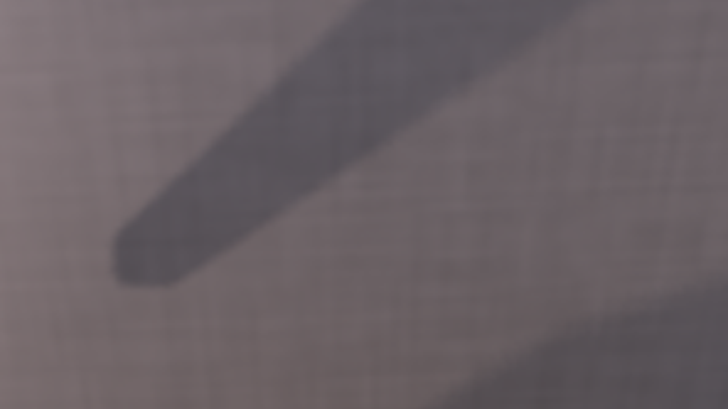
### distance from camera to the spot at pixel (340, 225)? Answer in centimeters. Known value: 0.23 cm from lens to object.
Roughly 11.6 cm. The 0.23 cm figure must have the wrong number or unit.

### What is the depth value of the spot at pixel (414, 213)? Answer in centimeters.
About 11.6 cm

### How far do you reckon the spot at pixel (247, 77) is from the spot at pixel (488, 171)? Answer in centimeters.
About 2.1 cm

